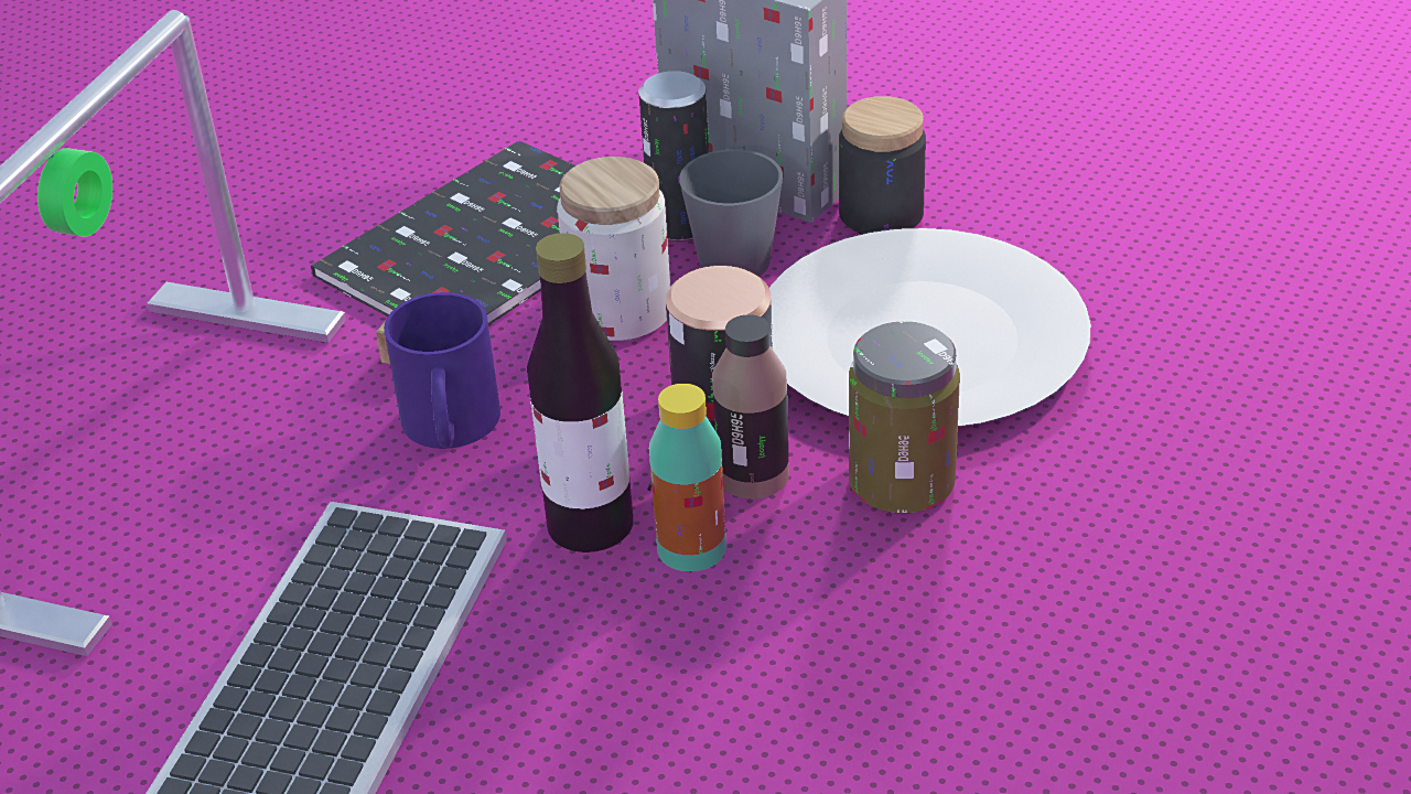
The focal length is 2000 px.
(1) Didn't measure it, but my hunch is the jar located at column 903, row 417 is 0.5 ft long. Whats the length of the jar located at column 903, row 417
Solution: Somewhere around 0.4 ft.
